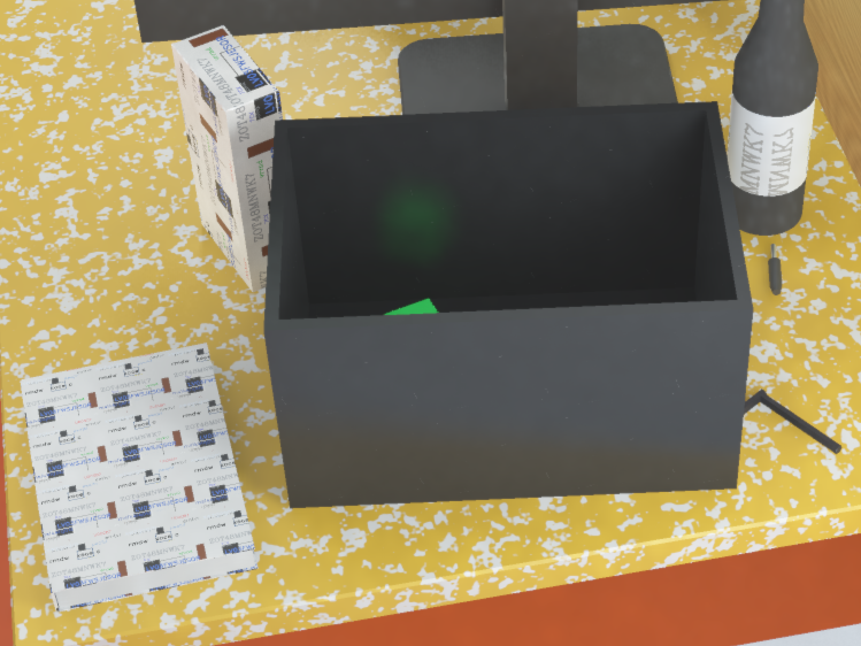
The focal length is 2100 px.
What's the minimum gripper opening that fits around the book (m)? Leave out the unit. 0.13
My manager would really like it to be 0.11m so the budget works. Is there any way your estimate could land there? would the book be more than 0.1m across Yes
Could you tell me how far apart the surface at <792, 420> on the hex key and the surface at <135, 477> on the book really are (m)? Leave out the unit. 0.45
